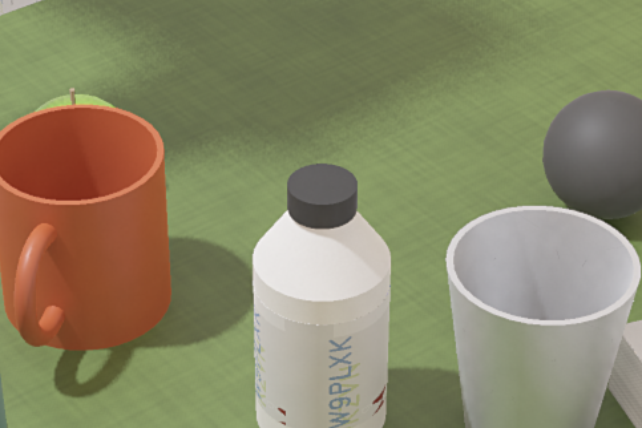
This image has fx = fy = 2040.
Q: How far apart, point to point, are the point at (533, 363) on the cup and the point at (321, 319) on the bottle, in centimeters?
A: 9.3 cm
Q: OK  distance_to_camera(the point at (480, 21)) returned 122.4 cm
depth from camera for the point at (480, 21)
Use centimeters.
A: 122.4 cm
